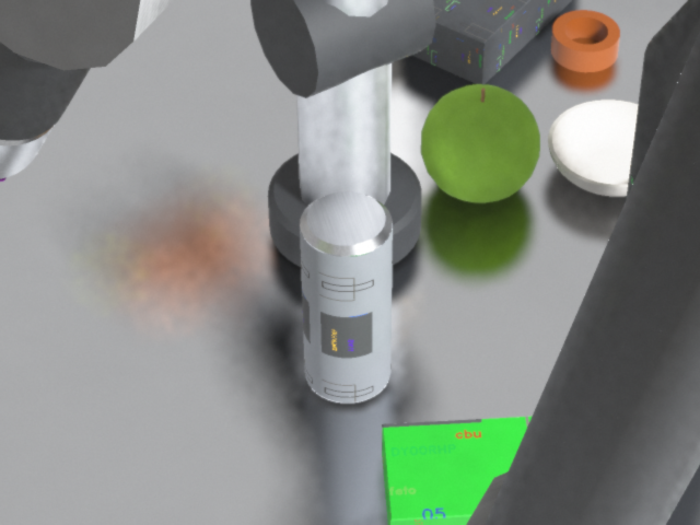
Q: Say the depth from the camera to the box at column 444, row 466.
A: 1134 mm.
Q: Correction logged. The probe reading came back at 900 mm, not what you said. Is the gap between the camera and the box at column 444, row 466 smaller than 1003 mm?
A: Yes.
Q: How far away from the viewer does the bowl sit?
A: 1089 mm.
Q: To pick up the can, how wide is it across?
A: 41 mm.
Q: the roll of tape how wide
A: 39 mm.
